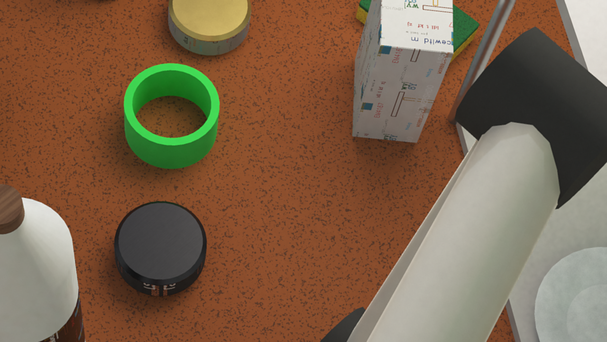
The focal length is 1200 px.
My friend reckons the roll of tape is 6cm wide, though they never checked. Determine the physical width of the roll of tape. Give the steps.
Distance ≈ 114.6 cm
Endpoints: (124, 116), (218, 116)
Apparent span = 218 - 124 = 94 px
Real span = distance * apparent span / focal length = 114.6 * 94 / 1200 = 9.0 cm
